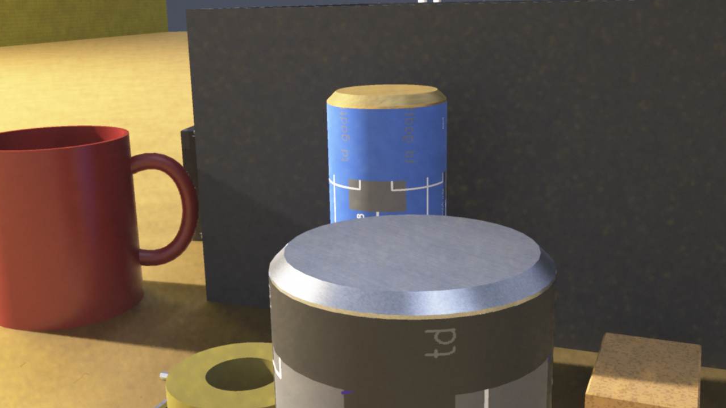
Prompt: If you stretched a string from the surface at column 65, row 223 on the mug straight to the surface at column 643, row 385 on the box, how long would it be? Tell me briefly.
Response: I'd say 30 centimeters.

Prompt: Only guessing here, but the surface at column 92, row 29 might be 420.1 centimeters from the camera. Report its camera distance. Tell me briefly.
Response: Approximately 447.3 centimeters.

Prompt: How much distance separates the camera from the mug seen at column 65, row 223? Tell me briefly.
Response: I'd estimate 43.3 centimeters.

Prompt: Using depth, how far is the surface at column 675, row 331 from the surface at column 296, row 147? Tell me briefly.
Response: I'd say 21.2 centimeters.

